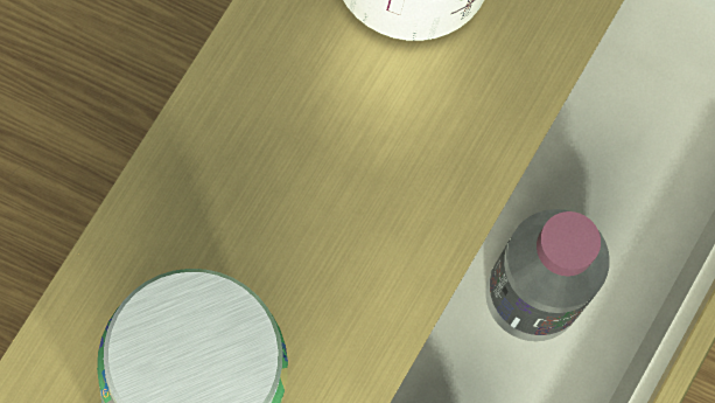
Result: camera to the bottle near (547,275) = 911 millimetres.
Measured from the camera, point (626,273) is 999 millimetres away.
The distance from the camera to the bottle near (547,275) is 911 millimetres.
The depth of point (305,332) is 849 millimetres.
